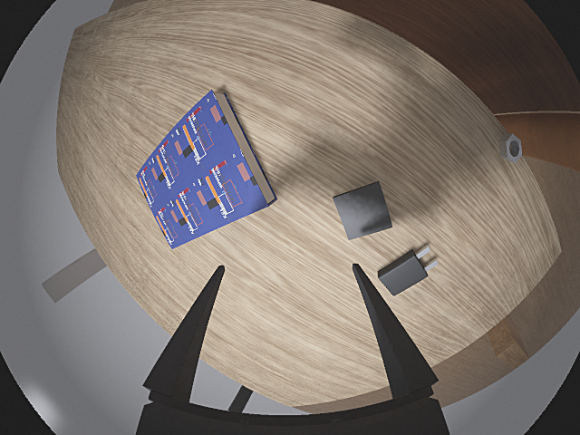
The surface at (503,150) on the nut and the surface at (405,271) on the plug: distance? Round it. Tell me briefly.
roughly 17 cm

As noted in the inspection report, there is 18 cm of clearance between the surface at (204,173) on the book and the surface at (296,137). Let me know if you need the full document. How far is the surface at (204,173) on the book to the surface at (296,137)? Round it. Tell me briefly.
The stated value is 18 cm.

